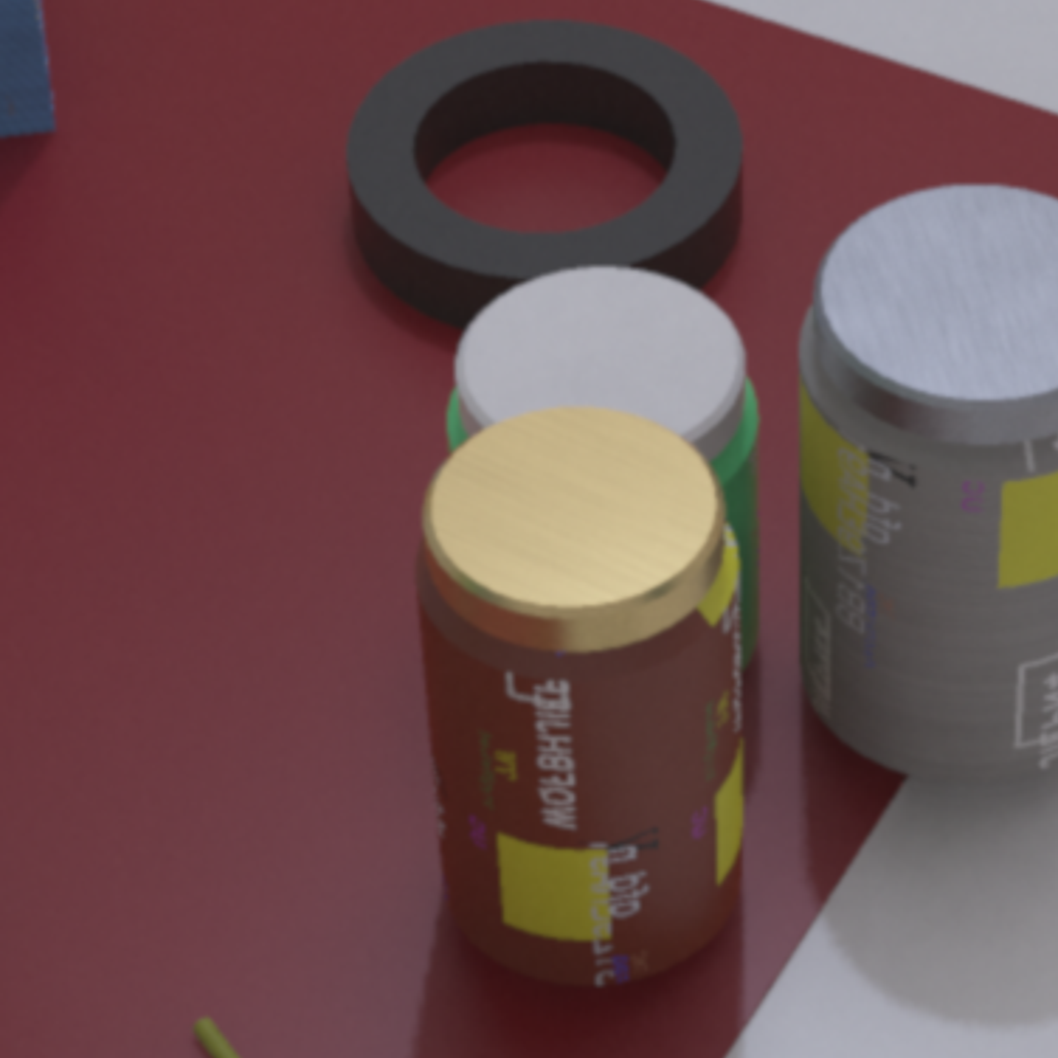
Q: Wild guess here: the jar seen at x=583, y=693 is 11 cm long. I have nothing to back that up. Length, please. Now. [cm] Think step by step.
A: Depth ~ 114.6 cm
Opposite edges: (566, 409), (604, 982)
Size in pixels = sqrt((604 - 566)**2 + (982 - 409)**2) = 574 px
Focal length ~ 4700 px
Actual size = depth * size in pixels / focal length = 114.6 * 574 / 4700 = 14.0 cm
